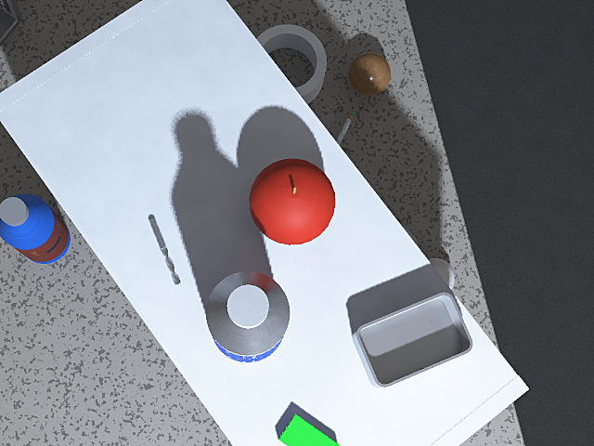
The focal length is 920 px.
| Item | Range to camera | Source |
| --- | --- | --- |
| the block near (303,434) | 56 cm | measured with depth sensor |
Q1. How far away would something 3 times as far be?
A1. 168 cm.

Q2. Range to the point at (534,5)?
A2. 159.9 cm.

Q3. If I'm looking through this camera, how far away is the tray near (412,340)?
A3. 58.3 cm.

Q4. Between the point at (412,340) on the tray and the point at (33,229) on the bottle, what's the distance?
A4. 33.9 cm.

